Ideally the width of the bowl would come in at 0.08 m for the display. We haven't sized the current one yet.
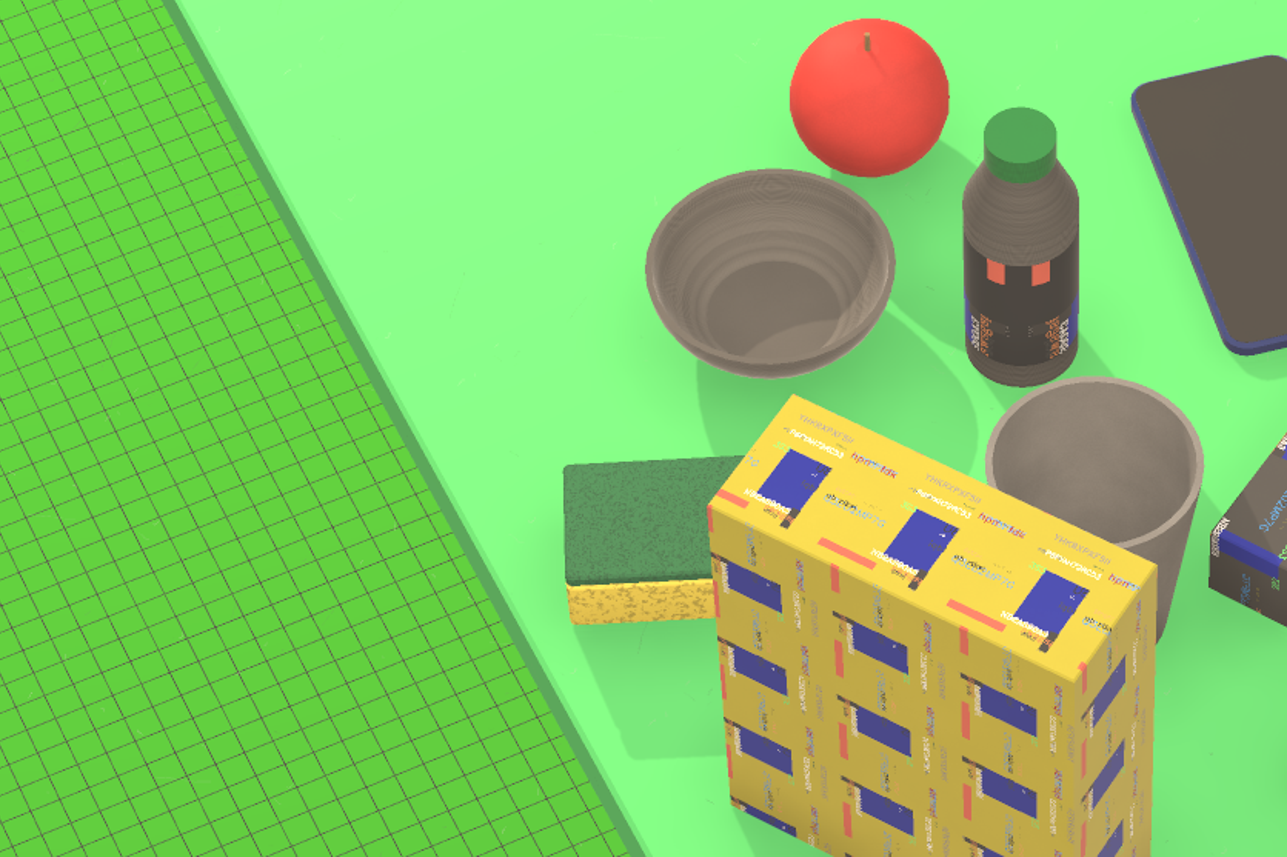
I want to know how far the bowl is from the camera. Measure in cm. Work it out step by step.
Real span ≈ 10.6 cm
Opposite edges: (645, 273), (893, 273)
Apparent span = 893 − 645 = 248 px
Focal length ≈ 5770 px
Depth = focal length × real span / apparent span = 5770 × 10.6 / 248 = 246.6 cm
